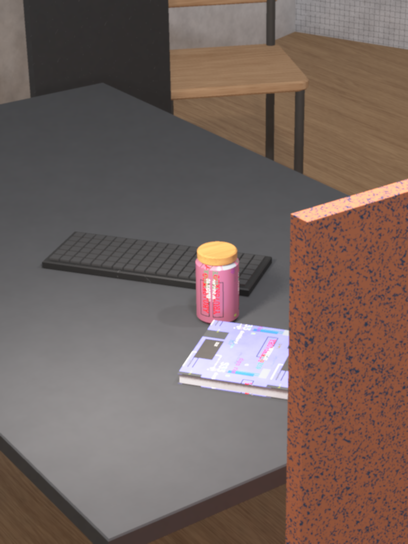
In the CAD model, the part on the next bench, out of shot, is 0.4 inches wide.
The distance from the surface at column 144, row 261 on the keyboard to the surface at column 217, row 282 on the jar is 9.4 inches.
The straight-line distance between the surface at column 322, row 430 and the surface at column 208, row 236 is 46.5 inches.
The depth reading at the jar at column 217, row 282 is 73.4 inches.
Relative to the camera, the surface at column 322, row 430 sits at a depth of 40.8 inches.
